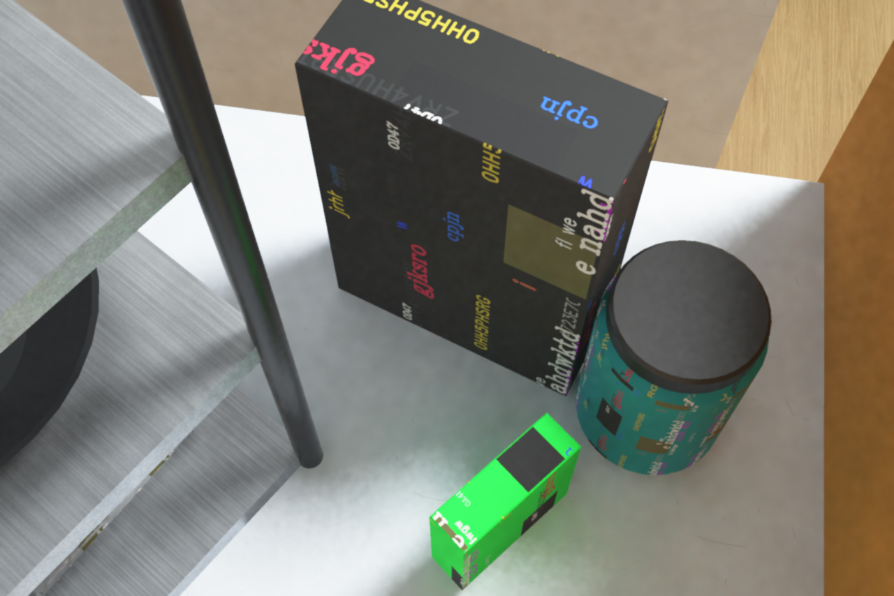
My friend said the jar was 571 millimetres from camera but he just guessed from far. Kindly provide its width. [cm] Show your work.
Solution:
Distance ≈ 53.4 cm
Edges: (597, 311), (739, 400)
Size in pixels = √((739 − 597)² + (400 − 311)²) = 168 px
Focal length ≈ 1090 px
Actual size = distance × size in pixels / focal length = 53.4 × 168 / 1090 = 8.2 cm
